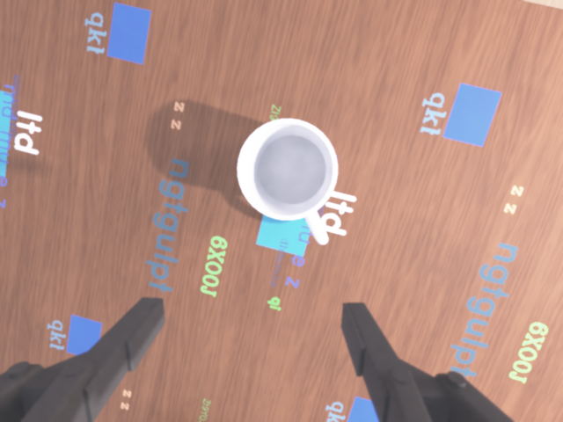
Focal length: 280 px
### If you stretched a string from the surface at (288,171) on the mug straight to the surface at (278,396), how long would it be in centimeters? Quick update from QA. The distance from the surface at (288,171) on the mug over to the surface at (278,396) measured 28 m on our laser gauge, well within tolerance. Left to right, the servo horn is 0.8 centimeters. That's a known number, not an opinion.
Roughly 27.8 centimeters. The 28 m figure must have the wrong number or unit.

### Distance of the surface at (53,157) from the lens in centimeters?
33.3 centimeters

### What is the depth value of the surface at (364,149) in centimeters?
30.2 centimeters

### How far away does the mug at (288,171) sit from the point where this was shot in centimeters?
30.8 centimeters

